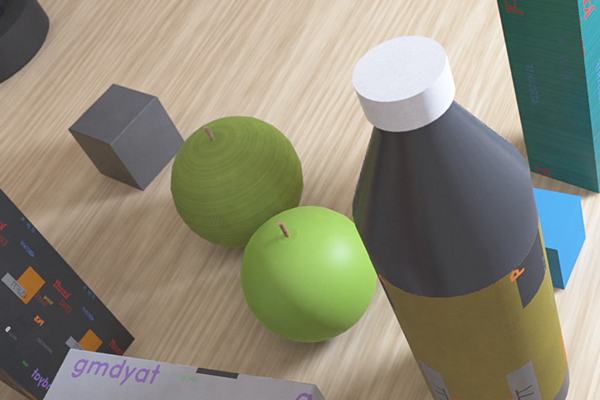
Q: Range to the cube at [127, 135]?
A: approximately 54.8 cm
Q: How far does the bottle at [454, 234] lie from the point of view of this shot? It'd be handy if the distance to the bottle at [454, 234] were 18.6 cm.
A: approximately 27.3 cm
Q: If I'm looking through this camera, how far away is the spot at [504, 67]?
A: approximately 53.3 cm
